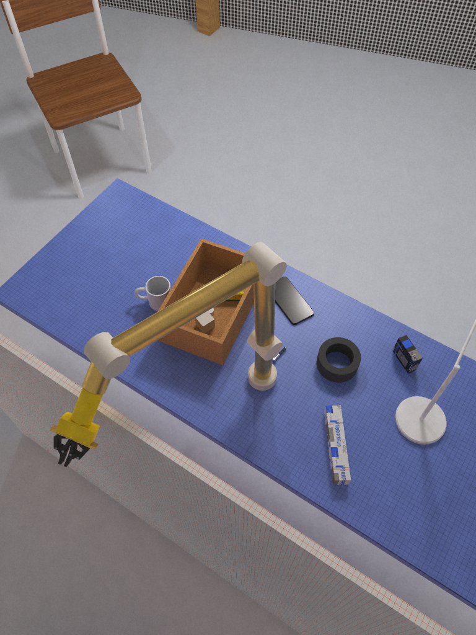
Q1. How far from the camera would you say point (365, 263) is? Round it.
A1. 2.7 metres.

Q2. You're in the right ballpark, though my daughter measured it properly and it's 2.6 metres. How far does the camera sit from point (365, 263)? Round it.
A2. 2.6 metres.

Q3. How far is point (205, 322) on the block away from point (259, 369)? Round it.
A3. 0.2 metres.

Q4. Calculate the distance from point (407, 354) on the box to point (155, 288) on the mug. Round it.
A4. 0.7 metres.

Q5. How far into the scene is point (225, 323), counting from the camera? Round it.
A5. 1.6 metres.

